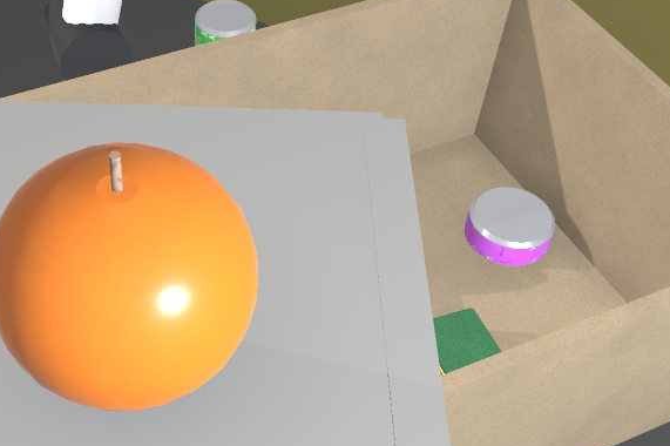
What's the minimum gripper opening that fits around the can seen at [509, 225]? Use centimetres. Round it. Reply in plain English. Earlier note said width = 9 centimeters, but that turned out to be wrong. Roughly 8 centimeters.
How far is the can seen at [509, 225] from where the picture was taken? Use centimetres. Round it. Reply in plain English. The can seen at [509, 225] sits about 103 centimeters away.
